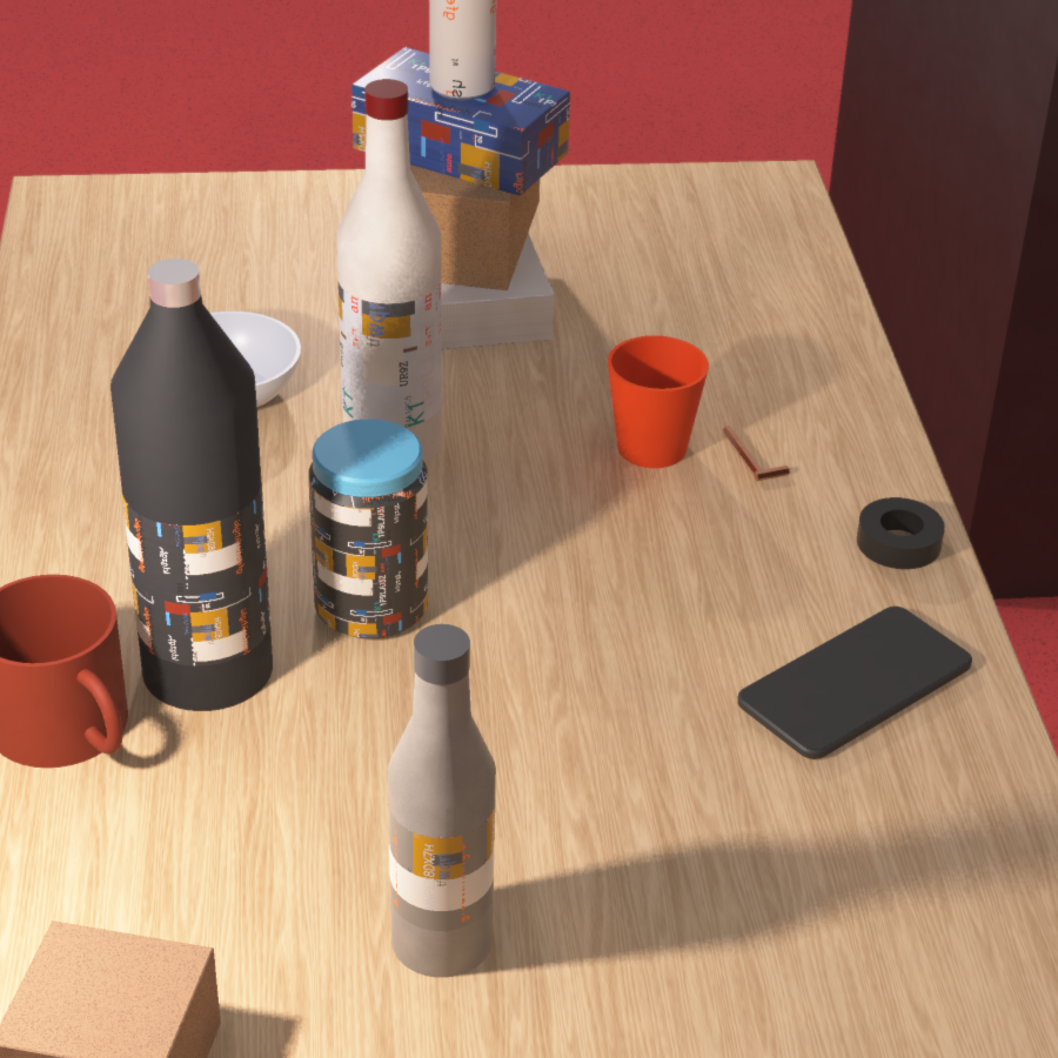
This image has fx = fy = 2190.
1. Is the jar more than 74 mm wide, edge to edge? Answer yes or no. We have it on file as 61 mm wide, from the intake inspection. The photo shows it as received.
No
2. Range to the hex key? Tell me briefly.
Depth: 1316 mm.
